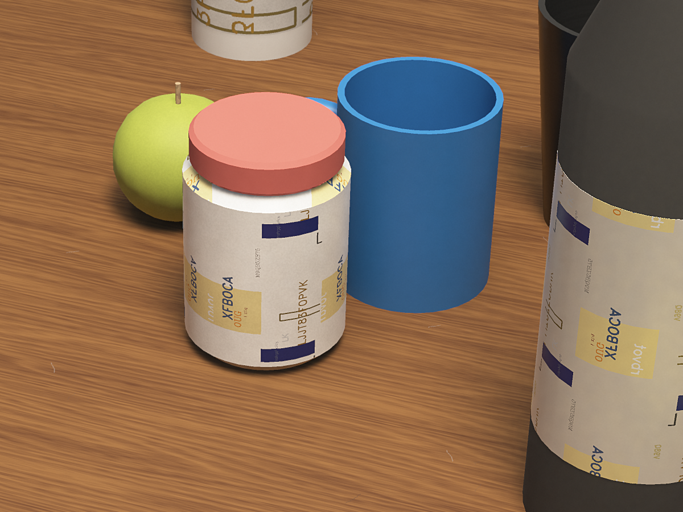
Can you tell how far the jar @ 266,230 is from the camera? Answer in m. 0.763 m
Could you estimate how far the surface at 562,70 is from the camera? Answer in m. 0.851 m
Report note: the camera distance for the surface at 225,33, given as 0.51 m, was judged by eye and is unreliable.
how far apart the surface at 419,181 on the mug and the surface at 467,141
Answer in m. 0.026 m
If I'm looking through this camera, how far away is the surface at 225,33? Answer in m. 1.042 m
